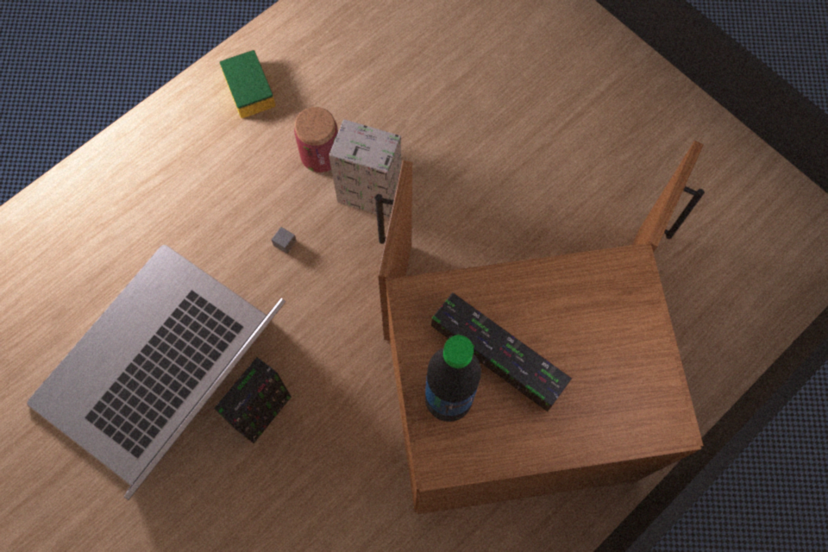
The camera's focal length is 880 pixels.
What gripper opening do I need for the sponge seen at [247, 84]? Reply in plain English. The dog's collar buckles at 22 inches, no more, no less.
Roughly 2.6 inches.

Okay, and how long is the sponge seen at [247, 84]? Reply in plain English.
Roughly 4.4 inches at its longest.

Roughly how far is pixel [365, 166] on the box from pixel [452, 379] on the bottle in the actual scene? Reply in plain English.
Somewhere around 20.8 inches.

